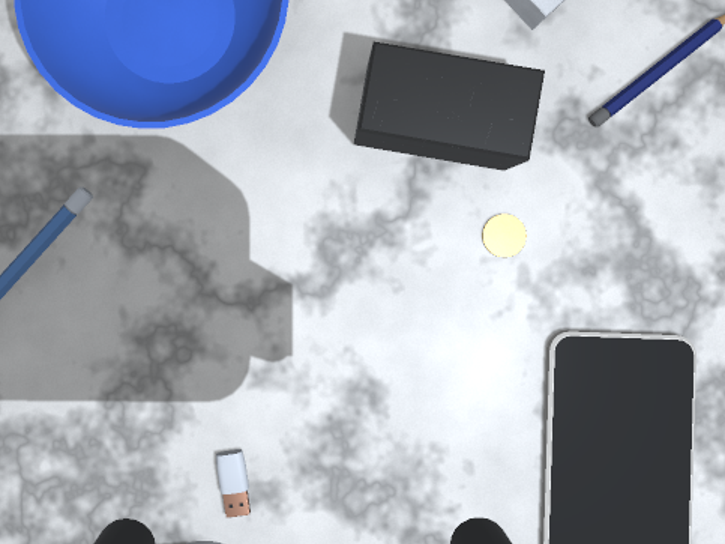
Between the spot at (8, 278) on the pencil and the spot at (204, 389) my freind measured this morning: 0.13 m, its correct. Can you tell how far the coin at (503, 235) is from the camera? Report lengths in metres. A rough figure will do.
Approximately 0.41 m.

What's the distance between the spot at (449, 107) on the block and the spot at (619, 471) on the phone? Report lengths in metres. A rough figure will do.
Approximately 0.23 m.

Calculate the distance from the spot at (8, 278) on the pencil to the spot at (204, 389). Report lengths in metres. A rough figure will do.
0.13 m.

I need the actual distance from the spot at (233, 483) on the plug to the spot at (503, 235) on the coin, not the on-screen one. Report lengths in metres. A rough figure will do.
Approximately 0.21 m.

